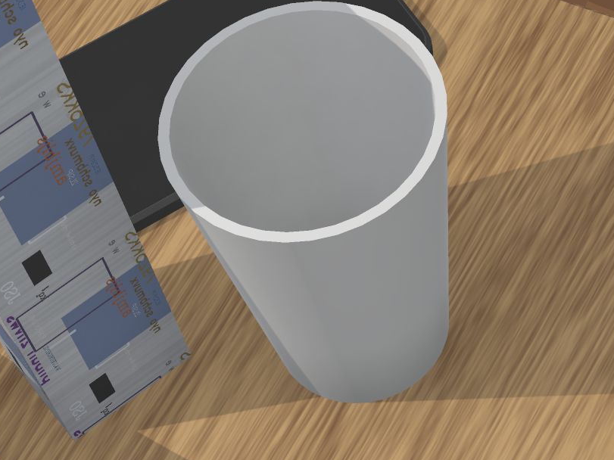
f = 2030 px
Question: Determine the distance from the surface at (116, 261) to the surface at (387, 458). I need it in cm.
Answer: about 9.9 cm

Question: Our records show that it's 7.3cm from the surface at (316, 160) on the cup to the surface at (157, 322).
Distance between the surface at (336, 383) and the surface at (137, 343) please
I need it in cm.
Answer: about 6.5 cm

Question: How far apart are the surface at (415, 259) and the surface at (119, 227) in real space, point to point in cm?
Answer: about 8.9 cm

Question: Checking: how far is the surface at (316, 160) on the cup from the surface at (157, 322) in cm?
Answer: 7.3 cm

